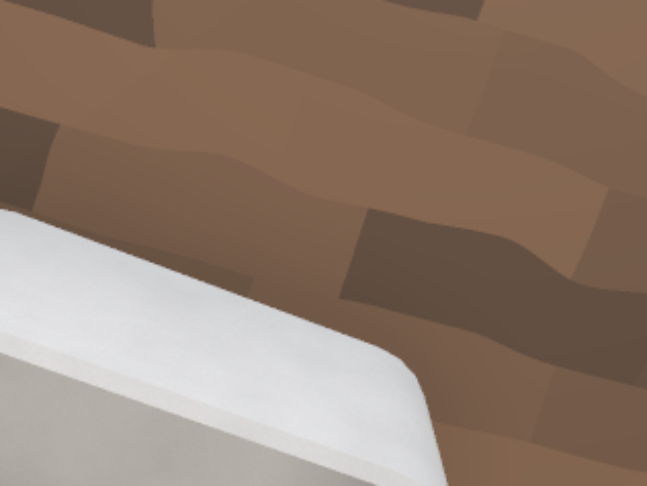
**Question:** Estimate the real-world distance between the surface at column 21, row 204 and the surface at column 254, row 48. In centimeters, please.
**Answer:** 8.8 cm

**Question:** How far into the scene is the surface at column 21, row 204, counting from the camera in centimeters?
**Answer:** 27.6 cm

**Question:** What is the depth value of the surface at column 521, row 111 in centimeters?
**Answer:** 26.8 cm

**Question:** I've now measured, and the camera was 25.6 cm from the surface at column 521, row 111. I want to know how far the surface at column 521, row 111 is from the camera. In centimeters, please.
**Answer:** 25.6 cm

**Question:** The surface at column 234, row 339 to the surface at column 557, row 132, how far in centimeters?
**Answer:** 11.3 cm

